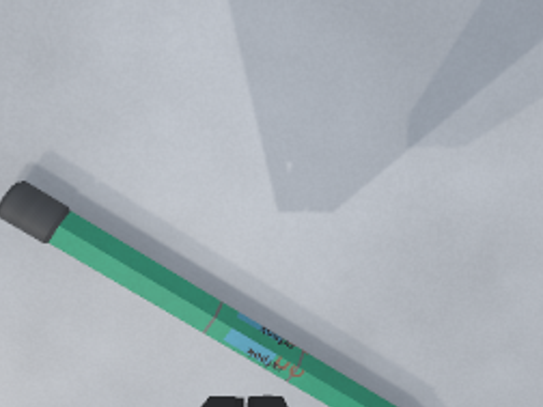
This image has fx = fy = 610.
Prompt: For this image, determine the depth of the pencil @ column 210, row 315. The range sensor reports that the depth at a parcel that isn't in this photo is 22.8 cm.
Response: Roughly 13.4 cm

